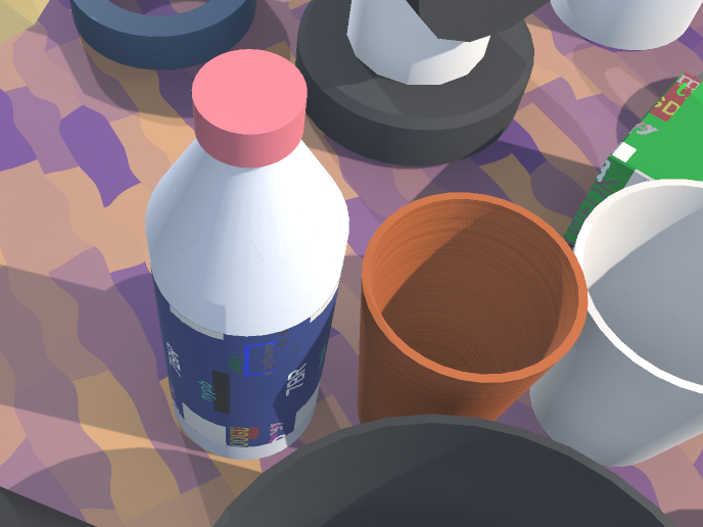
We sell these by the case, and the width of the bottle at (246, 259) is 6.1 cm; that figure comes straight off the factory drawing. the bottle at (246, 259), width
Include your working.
Actual span = 6.1 cm (your figure)
No estimate is needed, so the answer is 6.1 cm.
